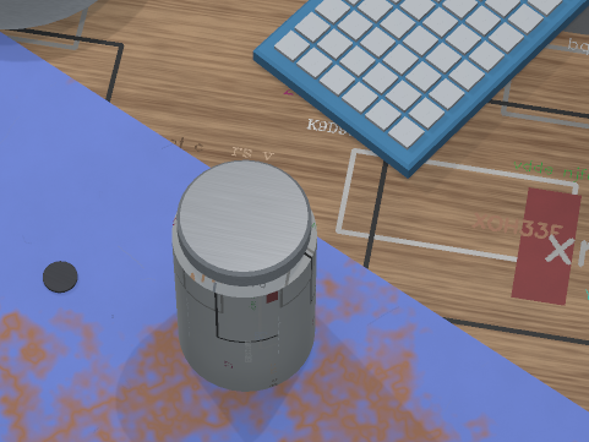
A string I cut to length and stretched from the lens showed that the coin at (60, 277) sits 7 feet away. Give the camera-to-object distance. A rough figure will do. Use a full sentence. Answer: The camera depth at the coin at (60, 277) is 7 feet.
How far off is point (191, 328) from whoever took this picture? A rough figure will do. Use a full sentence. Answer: The camera depth at point (191, 328) is 7 feet.
